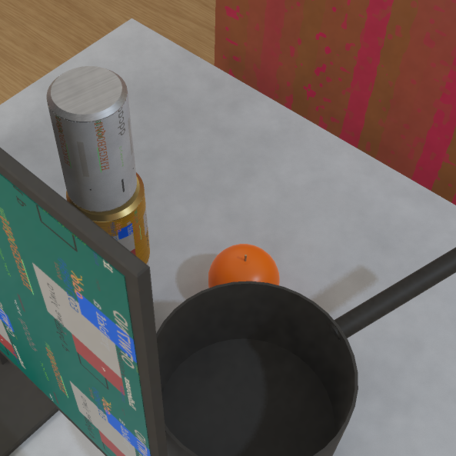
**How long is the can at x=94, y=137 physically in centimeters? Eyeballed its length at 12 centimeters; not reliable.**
about 13 cm

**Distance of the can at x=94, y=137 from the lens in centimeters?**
about 59.4 cm

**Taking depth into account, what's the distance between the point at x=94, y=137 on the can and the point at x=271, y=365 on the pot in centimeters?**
about 35.9 cm

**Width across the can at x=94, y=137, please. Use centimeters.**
about 6.3 cm

